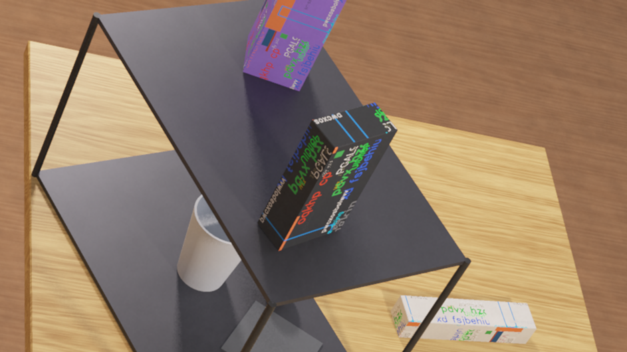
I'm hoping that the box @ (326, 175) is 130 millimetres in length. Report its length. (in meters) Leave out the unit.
0.19

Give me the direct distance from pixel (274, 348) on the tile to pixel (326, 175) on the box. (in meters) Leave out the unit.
0.42

